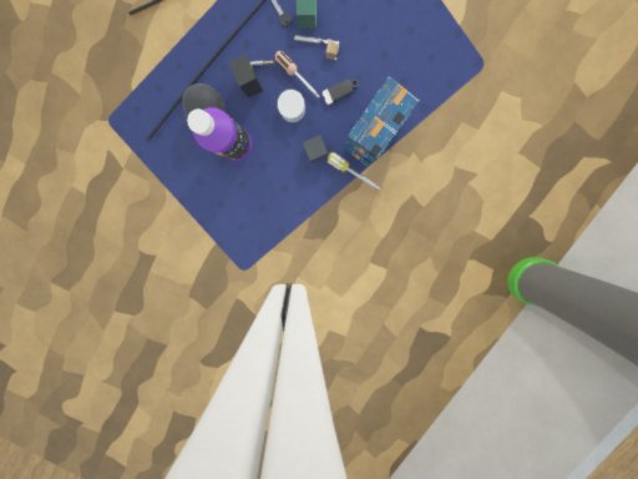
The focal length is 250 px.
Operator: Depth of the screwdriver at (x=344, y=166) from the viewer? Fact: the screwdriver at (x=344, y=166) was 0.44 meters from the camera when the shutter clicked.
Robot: The answer is 0.44 meters.
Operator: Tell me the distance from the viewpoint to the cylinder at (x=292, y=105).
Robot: 0.422 meters from the camera.
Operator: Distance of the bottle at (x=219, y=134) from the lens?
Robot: That's 0.353 meters.
